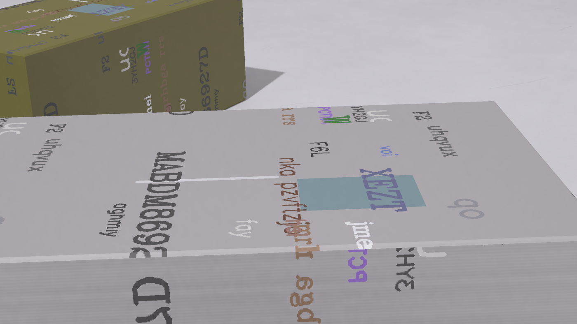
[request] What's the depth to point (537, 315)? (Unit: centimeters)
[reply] Maybe 17.9 cm.
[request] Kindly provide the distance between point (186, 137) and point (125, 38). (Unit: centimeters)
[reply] It's about 16.8 cm.
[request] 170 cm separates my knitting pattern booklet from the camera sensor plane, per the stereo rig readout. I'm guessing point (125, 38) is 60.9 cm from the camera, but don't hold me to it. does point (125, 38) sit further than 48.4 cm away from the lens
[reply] no
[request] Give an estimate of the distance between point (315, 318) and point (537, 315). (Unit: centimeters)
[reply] ~4.5 cm
